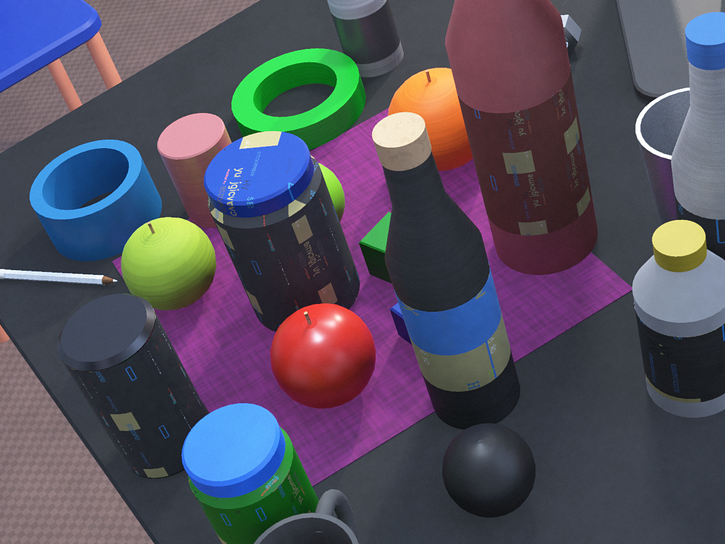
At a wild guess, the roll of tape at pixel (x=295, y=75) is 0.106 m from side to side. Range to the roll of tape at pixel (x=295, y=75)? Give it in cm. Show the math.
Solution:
Real span ~ 11.3 cm
Edges: (237, 121), (361, 80)
Apparent span = sqrt((361 - 237)**2 + (121 - 80)**2) = 131 px
Focal length ~ 1300 px
Depth = focal length * real span / apparent span = 1300 * 11.3 / 131 = 112.1 cm
